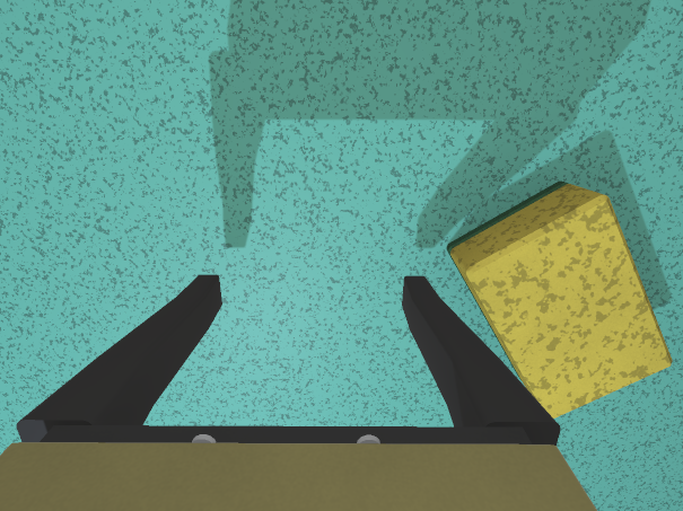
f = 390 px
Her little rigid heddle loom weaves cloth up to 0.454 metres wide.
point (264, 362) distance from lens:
0.212 metres.
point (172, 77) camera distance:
0.162 metres.
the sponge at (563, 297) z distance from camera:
0.164 metres.
